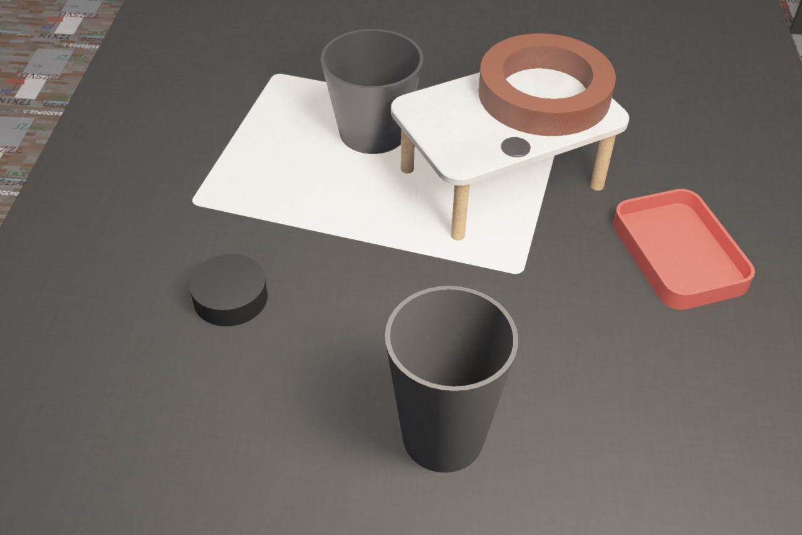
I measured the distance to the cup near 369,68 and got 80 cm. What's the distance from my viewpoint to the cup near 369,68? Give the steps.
Distance = 80.0 cm (from the question)
There's nothing to calculate: the depth is 80.0 cm.
